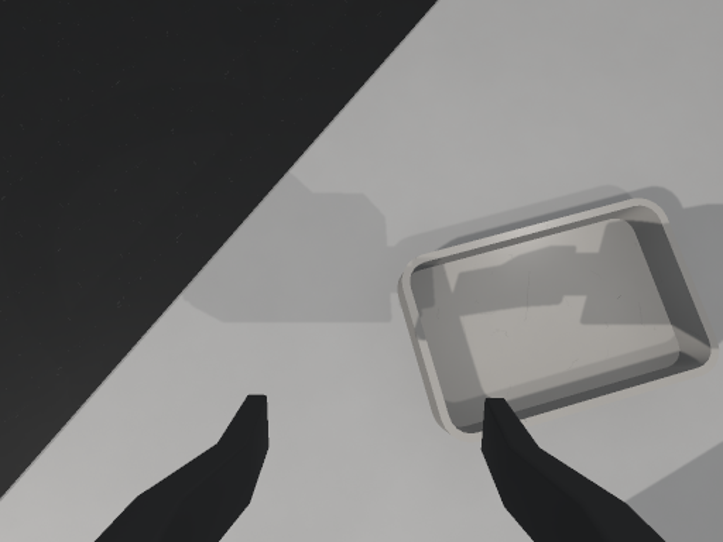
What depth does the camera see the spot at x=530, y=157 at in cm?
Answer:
29.2
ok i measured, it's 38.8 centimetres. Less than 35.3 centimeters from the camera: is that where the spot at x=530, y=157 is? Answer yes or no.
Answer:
no
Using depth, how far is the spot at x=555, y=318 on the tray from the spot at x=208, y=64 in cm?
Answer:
153.4
